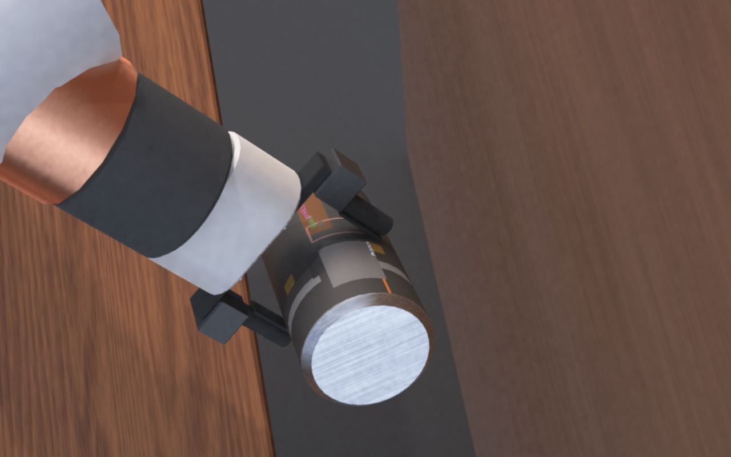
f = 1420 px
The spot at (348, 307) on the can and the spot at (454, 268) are 91.3 centimeters apart.
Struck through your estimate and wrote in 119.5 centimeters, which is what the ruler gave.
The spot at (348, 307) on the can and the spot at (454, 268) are 119.5 centimeters apart.
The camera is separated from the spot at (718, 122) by 61.2 centimeters.
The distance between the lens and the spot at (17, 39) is 75.4 centimeters.
